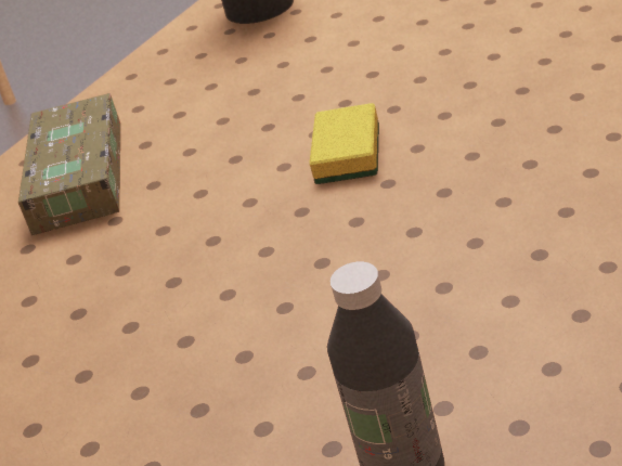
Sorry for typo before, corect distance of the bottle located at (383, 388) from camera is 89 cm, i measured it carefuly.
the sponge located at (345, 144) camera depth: 136.1 cm.
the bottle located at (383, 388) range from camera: 89 cm.
